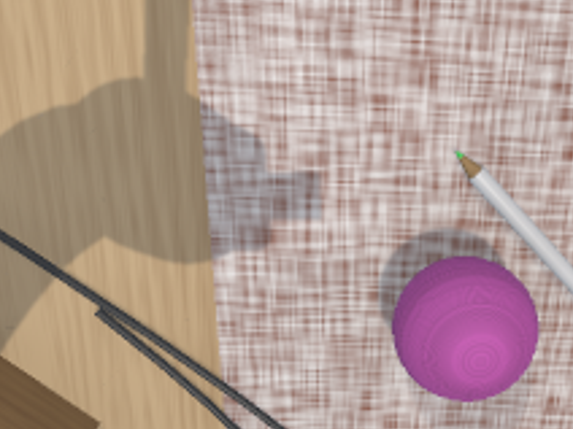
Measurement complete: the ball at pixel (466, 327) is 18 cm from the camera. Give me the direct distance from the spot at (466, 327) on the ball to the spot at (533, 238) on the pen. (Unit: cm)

approximately 6 cm

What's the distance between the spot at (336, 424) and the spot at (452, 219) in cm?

approximately 11 cm

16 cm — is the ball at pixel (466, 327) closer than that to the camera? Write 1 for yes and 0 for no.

0

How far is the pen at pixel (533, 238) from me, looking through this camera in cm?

approximately 22 cm

